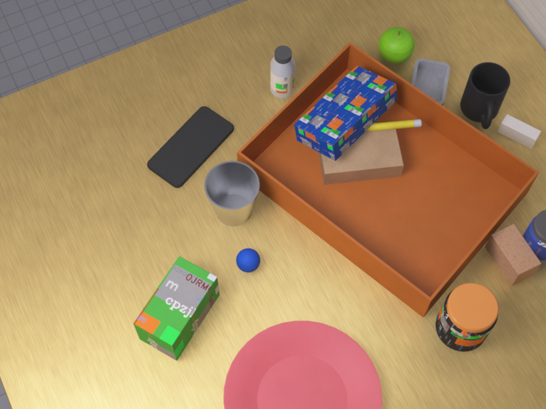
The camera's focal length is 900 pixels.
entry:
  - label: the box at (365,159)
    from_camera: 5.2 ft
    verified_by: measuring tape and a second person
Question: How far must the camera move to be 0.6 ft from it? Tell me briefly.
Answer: That would be 4.6 ft.

